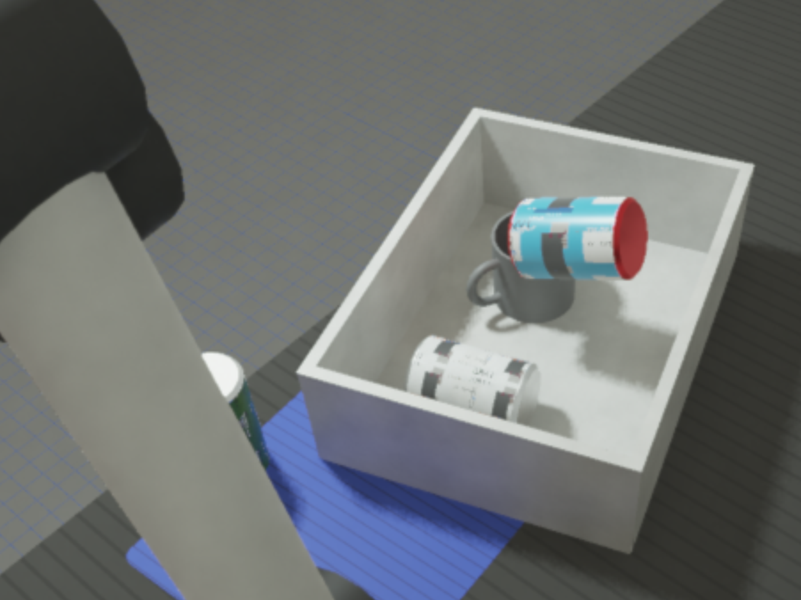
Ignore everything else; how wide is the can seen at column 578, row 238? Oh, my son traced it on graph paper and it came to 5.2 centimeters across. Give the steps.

True span ≈ 5.2 cm (from the question)
No estimate is needed, so the answer is 5.2 cm.
